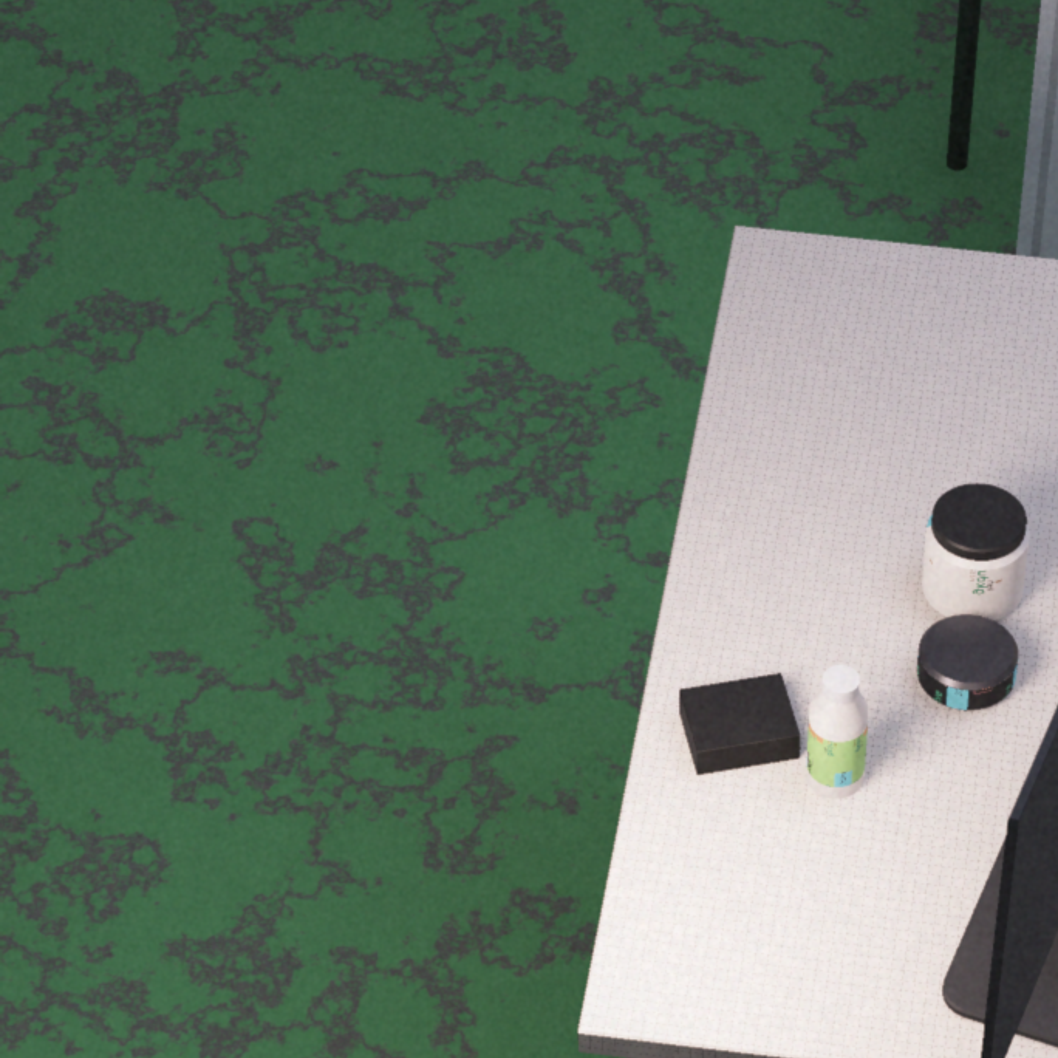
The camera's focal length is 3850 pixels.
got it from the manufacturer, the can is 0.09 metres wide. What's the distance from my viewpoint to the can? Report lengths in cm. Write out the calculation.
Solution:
Actual size = 9.0 cm (your figure)
Opposite edges: (918, 662), (1017, 662)
Apparent size = 1017 - 918 = 99 px
Distance from the camera = focal length · actual size / apparent size = 3850 · 9.0 / 99 = 350.0 cm
